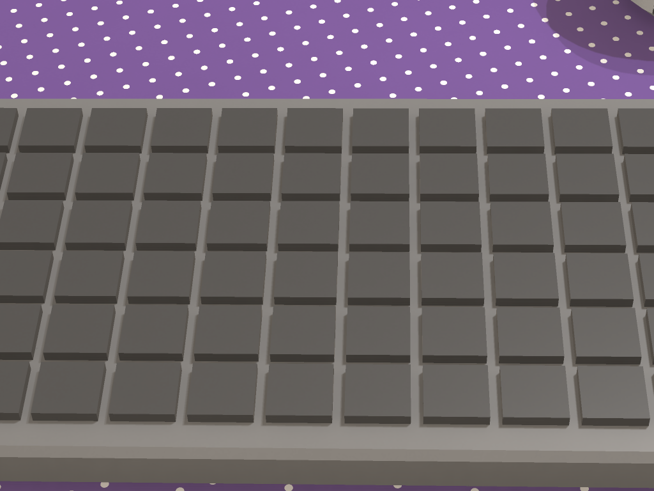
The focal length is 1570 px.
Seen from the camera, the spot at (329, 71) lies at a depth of 49 centimeters.
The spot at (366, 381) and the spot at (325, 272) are 4 centimeters apart.
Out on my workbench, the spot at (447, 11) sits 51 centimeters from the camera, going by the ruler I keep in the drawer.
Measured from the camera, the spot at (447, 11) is 51 centimeters away.
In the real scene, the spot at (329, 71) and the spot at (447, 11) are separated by 5 centimeters, point to point.
